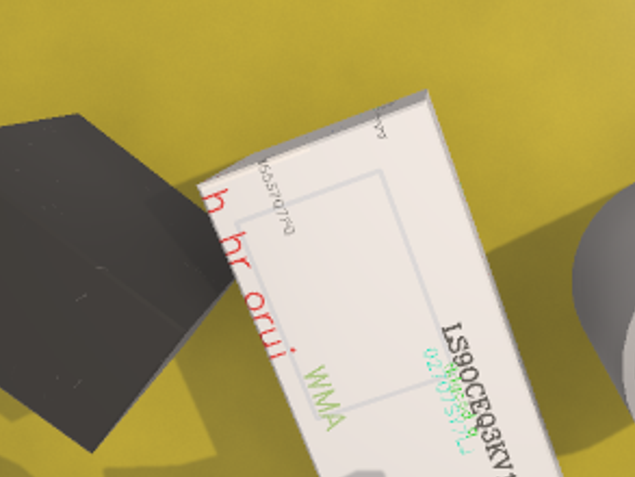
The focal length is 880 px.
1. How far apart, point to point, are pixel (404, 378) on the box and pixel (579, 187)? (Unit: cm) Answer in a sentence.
The segment joining pixel (404, 378) on the box and pixel (579, 187) has a length of 9.2 centimetres.
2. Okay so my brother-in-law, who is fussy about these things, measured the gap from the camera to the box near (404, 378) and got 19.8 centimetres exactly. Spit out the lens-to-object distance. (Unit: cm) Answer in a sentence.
The depth of the box near (404, 378) is 19.8 centimetres.
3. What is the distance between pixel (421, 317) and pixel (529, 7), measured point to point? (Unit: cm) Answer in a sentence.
Measured in 3D, the distance from pixel (421, 317) to pixel (529, 7) is 9.6 centimetres.
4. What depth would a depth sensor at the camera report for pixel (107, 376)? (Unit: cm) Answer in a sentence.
The z-distance from the camera to pixel (107, 376) is 19 centimetres.
